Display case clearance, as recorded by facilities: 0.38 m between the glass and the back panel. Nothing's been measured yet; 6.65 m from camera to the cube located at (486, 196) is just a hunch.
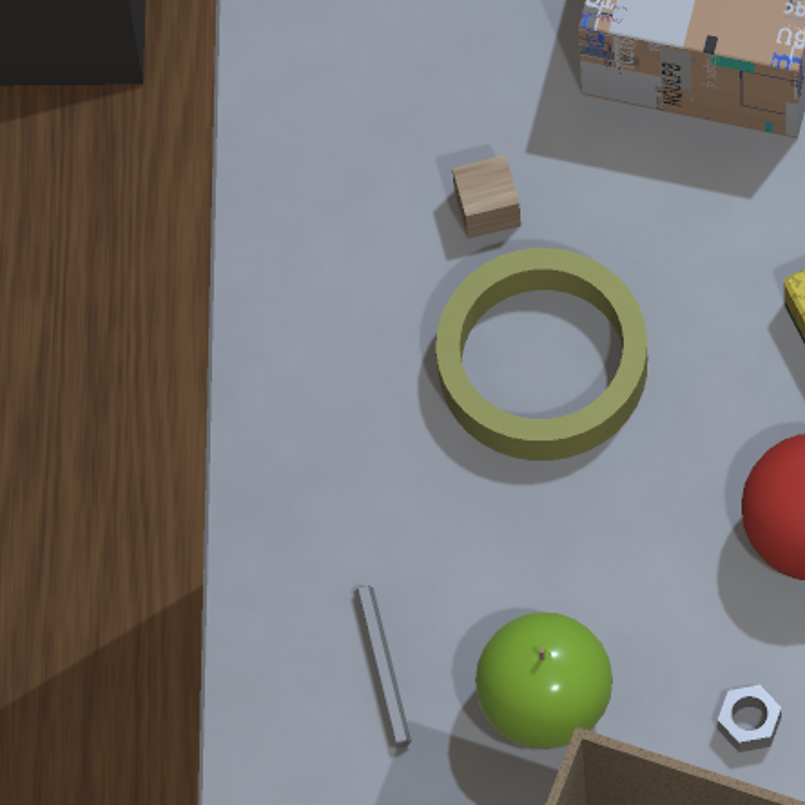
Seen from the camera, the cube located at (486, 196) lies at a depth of 3.49 m.
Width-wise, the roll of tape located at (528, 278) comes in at 0.1 m.
